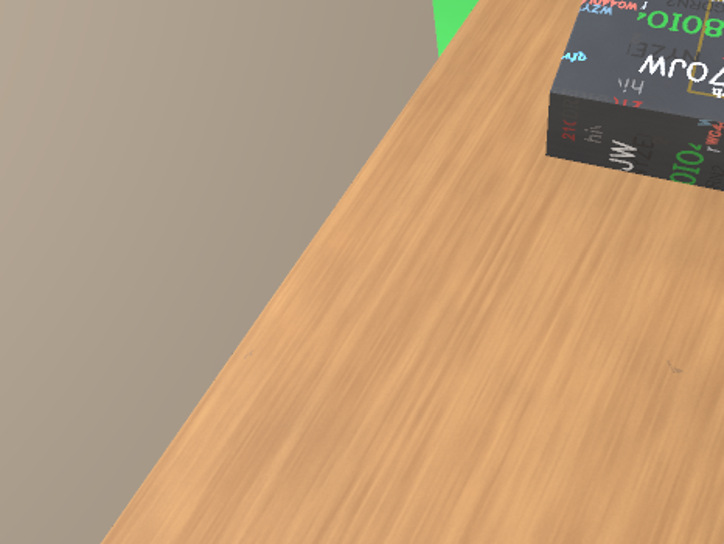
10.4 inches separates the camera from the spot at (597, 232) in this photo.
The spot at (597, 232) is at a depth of 10.4 inches.
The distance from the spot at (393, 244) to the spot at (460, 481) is 3.7 inches.
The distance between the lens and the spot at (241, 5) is 22.6 inches.
